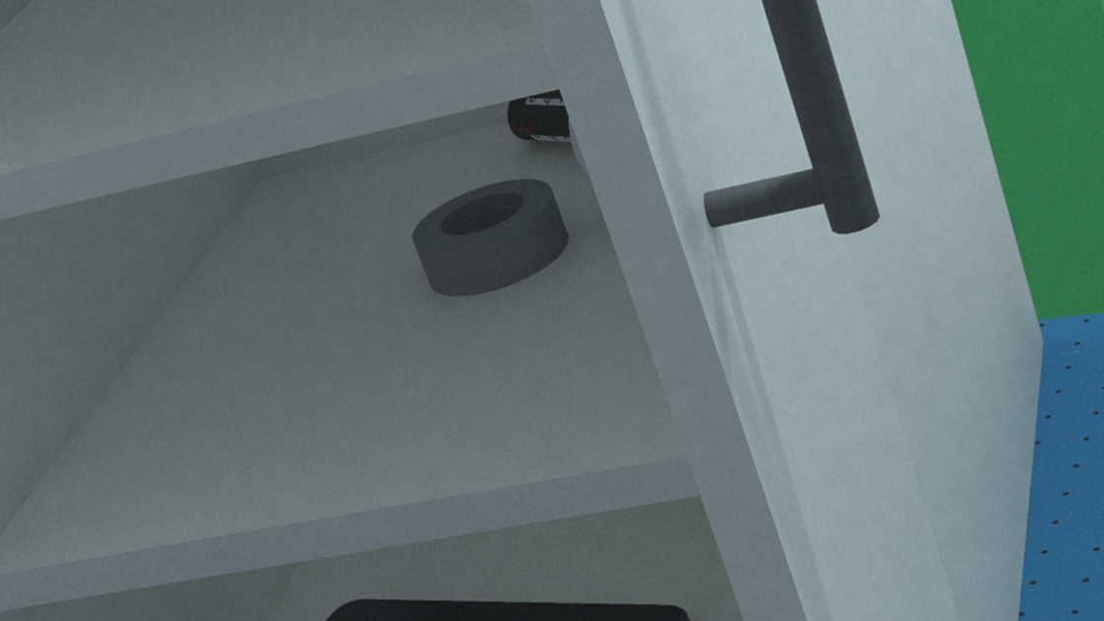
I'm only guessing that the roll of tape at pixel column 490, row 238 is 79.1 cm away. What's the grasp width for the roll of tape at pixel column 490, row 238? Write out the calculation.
Distance ≈ 87.4 cm
Endpoints: (422, 263), (559, 212)
Apparent size = √((559 − 422)² + (263 − 212)²) = 146 px
Focal length ≈ 2450 px
Real size = distance × apparent size ÷ focal length = 87.4 × 146 ÷ 2450 = 5.2 cm
